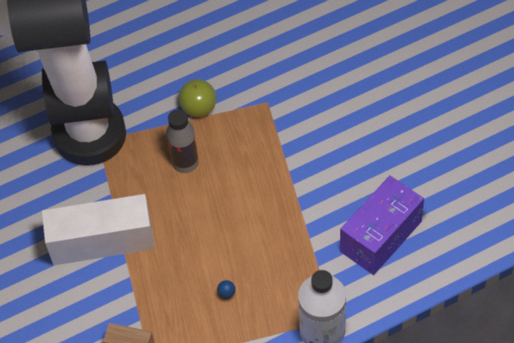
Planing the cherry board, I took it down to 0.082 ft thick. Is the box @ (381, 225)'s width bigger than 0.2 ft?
Yes

